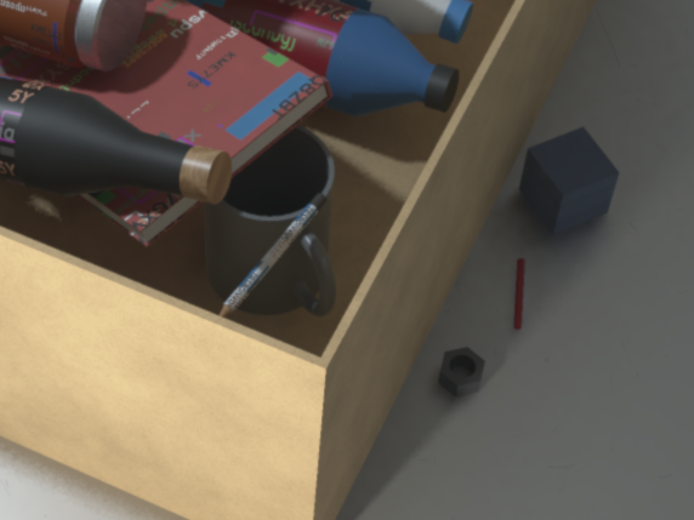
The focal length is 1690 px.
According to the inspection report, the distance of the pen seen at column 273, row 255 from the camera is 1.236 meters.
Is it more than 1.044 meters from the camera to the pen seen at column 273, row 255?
Yes
